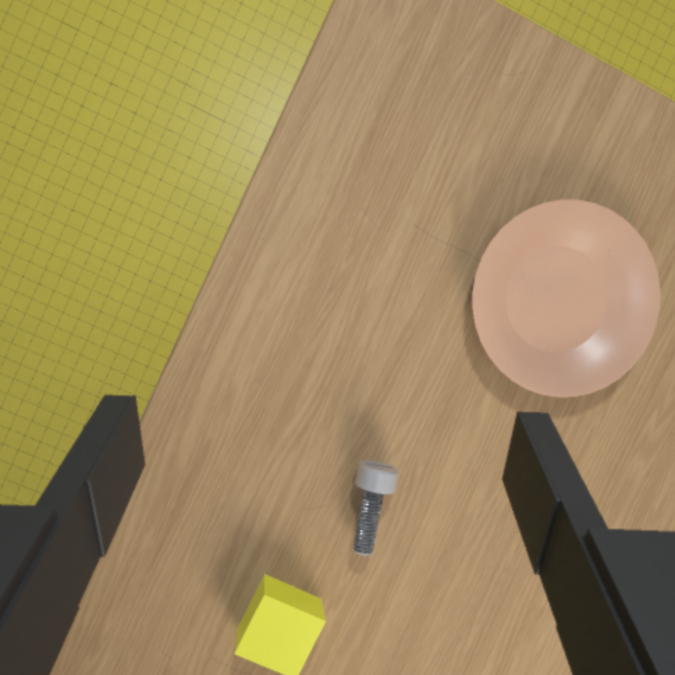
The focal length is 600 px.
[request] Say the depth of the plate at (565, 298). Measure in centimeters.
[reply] 46cm
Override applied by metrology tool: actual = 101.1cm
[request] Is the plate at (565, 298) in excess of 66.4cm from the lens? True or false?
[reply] true
